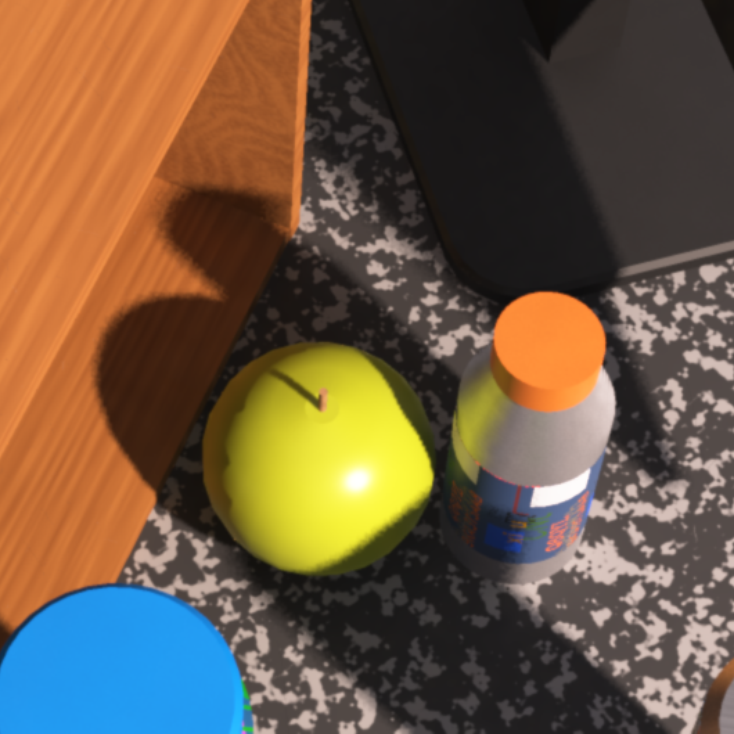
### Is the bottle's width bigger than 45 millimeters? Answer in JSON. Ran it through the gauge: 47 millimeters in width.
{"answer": true}

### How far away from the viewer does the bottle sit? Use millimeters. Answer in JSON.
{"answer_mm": 854}

